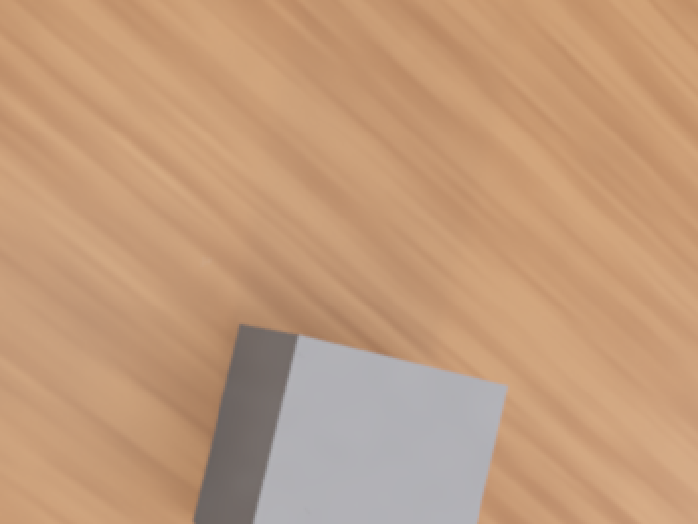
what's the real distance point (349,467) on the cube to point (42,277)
0.089 metres.
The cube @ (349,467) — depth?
0.259 metres.
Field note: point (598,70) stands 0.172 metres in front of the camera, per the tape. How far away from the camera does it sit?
0.172 metres.
